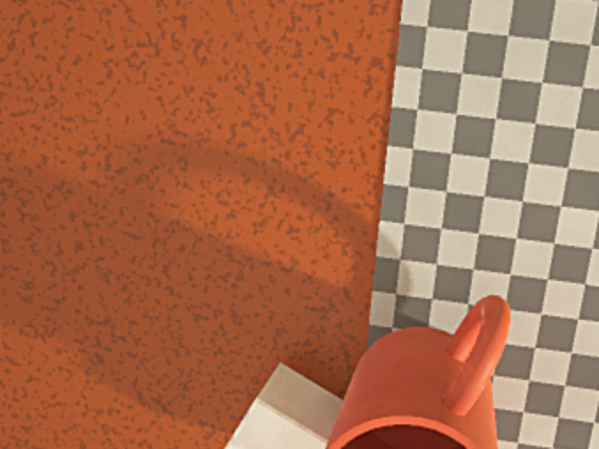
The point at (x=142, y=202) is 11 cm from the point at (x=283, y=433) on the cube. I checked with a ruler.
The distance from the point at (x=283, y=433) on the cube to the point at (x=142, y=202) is 11 cm.
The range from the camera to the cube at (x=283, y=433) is 23.5 cm.
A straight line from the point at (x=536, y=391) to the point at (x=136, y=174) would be 18.6 cm long.
